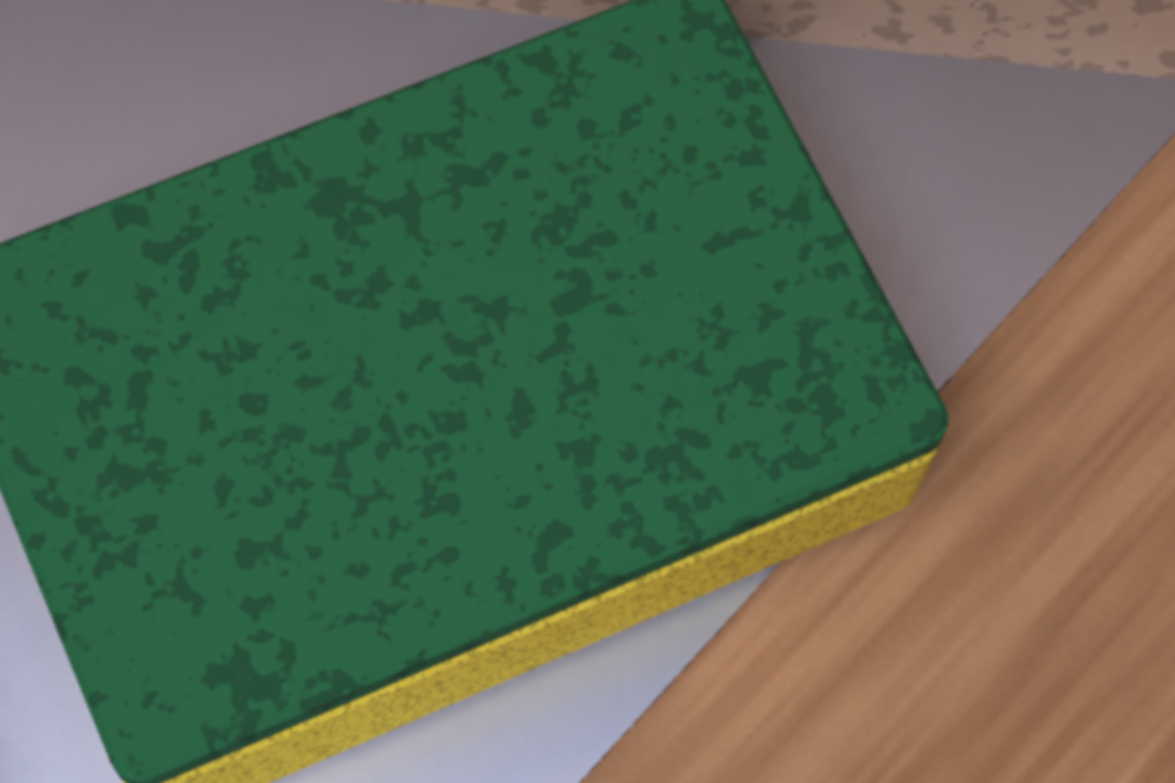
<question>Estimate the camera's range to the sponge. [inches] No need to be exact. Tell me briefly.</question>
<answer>Close to 11 inches.</answer>
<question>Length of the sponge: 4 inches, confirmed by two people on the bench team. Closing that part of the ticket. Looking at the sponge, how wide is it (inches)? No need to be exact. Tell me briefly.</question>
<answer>3 inches</answer>
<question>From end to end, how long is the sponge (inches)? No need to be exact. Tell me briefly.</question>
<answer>It's 4 inches.</answer>
